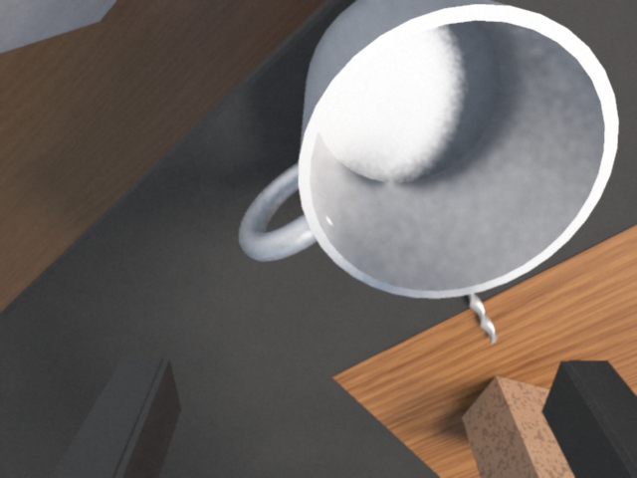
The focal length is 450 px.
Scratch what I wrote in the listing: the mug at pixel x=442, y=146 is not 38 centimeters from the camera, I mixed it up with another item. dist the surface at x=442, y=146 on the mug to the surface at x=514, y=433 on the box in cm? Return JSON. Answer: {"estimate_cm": 17.4}
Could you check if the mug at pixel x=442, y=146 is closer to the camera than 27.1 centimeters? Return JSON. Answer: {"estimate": true}
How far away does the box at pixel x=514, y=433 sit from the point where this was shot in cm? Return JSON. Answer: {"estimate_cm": 26}
